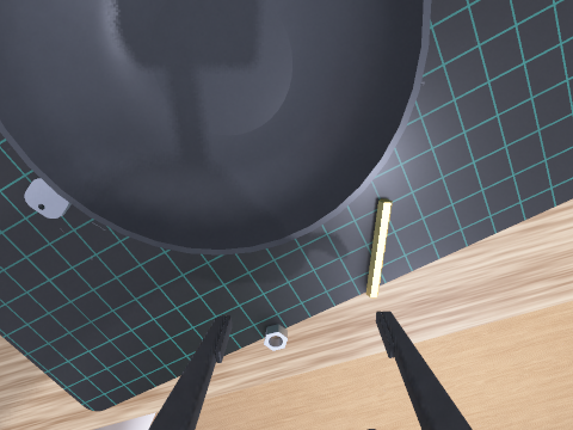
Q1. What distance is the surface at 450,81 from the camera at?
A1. 16 centimeters

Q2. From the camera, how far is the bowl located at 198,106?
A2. 16.4 centimeters

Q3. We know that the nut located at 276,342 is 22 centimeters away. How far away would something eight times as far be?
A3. 176 centimeters

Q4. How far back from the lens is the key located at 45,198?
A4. 18.3 centimeters

